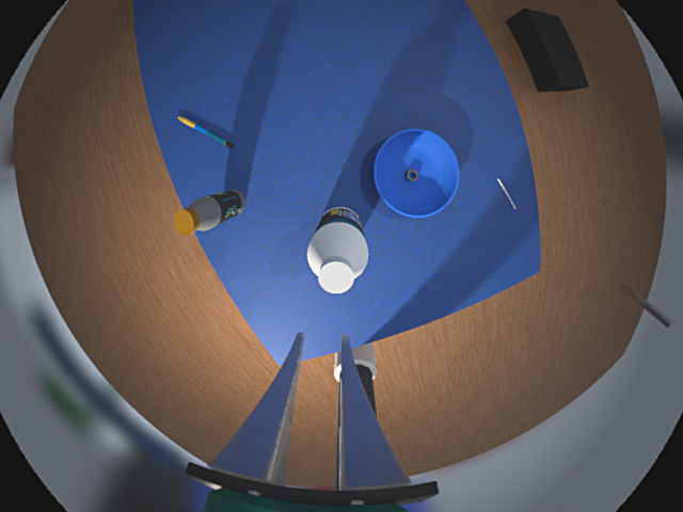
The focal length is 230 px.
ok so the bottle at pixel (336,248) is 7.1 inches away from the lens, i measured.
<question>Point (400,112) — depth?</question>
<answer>about 9.6 inches</answer>
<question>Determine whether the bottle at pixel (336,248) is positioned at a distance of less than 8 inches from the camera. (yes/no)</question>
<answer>yes</answer>
